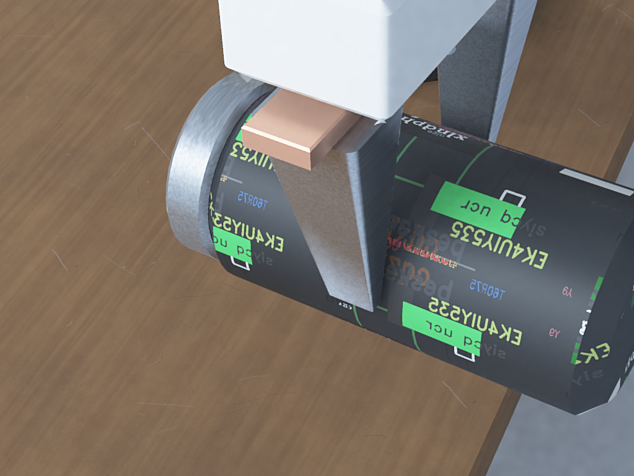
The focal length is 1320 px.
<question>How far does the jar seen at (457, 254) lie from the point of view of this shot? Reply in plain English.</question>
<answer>Roughly 341mm.</answer>
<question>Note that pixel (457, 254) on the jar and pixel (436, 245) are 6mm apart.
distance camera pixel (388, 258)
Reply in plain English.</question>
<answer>That's 349mm.</answer>
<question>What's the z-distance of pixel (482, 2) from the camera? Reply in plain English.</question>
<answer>The camera is 304mm from pixel (482, 2).</answer>
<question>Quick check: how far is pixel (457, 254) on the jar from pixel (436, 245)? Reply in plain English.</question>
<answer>Using the given value, 6mm.</answer>
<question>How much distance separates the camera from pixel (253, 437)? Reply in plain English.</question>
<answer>It's 574mm away.</answer>
